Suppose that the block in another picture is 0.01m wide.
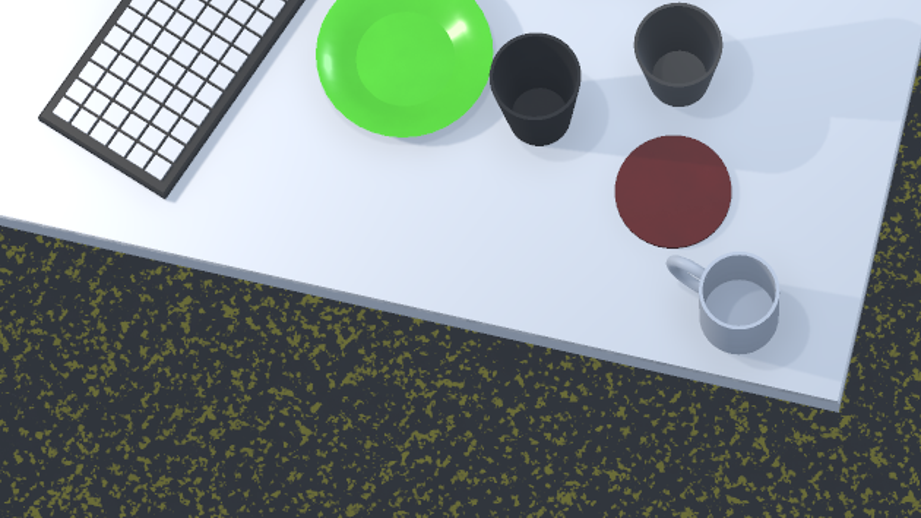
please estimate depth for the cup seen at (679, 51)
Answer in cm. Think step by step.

Real size ~ 7.0 cm
Edge pixels: (636, 54), (719, 54)
Apparent size = 719 - 636 = 83 px
Focal length ~ 5340 px
Depth = focal length * real size / apparent size = 5340 * 7.0 / 83 = 450.4 cm
